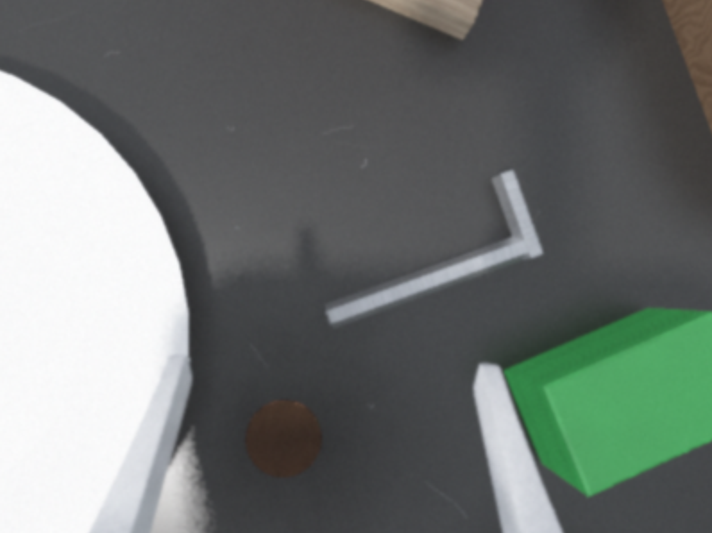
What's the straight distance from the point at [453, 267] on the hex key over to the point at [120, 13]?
13.4 centimeters
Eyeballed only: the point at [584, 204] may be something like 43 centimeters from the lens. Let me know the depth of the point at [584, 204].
19.7 centimeters
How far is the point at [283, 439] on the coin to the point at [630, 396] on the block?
10.2 centimeters
